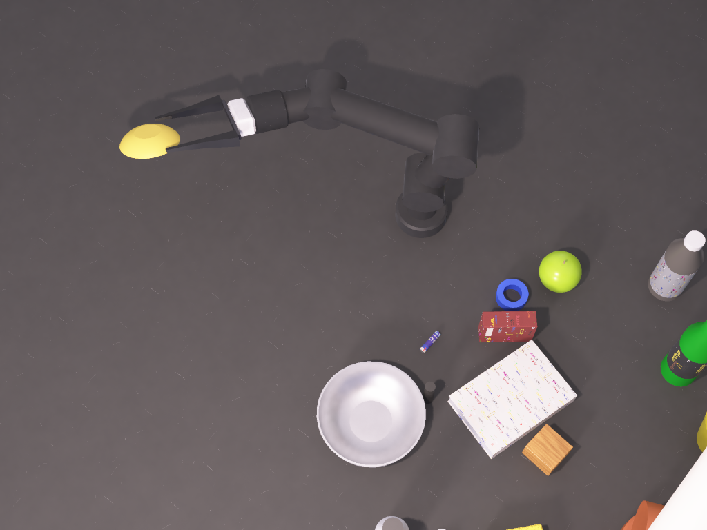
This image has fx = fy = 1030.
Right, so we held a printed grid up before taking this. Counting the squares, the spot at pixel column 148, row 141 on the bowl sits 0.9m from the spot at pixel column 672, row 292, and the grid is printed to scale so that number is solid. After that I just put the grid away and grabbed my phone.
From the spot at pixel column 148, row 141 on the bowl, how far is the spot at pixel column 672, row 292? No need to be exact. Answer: 0.9m
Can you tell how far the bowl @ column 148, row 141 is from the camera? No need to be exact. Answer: 1.7m
